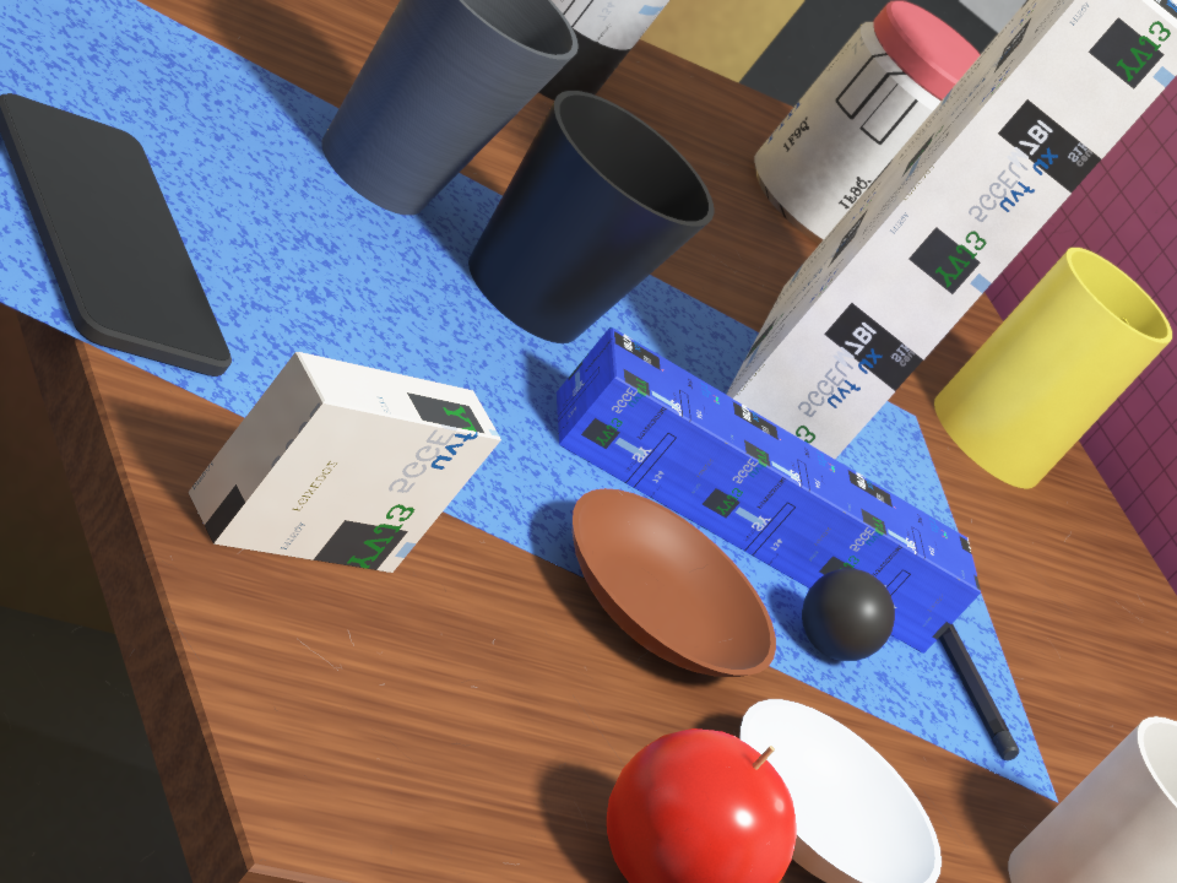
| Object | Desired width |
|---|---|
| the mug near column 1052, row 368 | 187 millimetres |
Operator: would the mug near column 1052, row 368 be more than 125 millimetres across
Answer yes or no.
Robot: no
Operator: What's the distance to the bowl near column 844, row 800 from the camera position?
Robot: 1234 millimetres
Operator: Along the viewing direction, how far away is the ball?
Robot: 1305 millimetres
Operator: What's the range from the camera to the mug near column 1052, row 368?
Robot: 1568 millimetres
